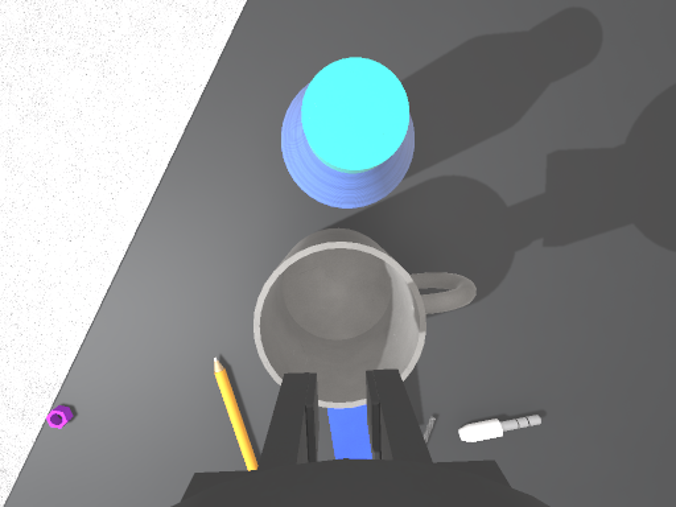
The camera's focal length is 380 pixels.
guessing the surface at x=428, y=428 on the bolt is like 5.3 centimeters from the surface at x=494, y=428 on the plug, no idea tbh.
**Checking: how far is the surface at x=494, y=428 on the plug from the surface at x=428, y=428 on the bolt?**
4.6 centimeters

